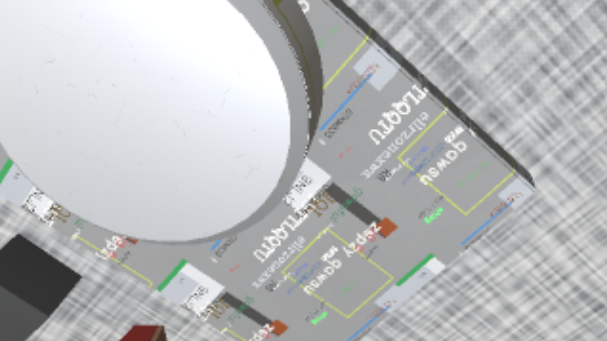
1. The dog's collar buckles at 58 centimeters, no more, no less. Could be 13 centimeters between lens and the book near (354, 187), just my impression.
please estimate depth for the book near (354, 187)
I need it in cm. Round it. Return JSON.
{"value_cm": 20}
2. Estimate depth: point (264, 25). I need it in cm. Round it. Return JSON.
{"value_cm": 15}
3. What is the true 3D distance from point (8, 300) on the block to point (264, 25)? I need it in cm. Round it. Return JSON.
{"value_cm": 15}
